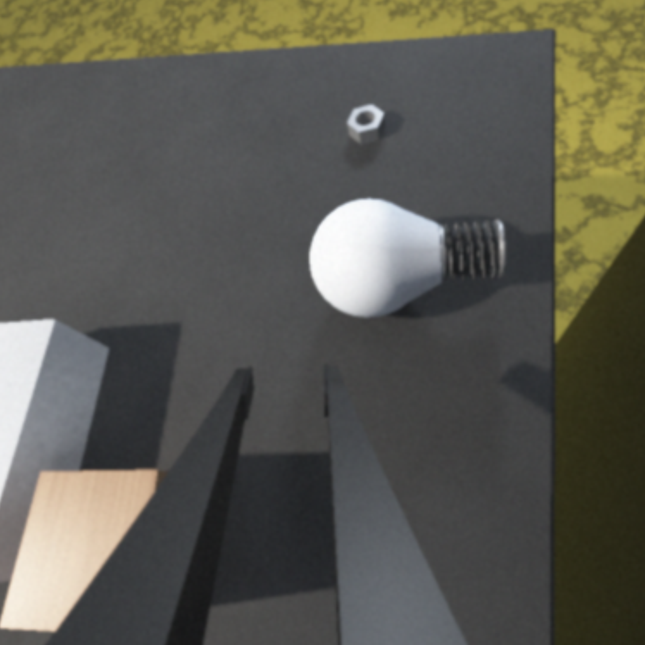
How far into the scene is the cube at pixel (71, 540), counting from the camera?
159 mm from the camera.
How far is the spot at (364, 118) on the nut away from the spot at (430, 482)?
Around 210 mm, point to point.
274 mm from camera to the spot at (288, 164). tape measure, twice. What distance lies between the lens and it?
The camera is 274 mm from the spot at (288, 164).
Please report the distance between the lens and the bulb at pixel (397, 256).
Depth: 178 mm.
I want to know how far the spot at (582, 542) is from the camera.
Depth: 514 mm.
